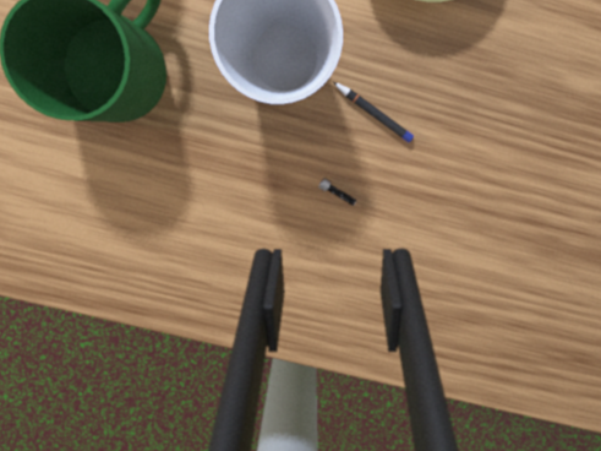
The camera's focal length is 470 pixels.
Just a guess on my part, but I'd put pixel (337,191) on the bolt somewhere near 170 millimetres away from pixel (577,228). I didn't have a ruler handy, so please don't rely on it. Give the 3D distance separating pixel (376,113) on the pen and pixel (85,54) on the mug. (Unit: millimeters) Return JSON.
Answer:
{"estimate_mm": 256}
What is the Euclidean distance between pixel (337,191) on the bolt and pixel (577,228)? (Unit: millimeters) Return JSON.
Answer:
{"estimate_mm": 235}
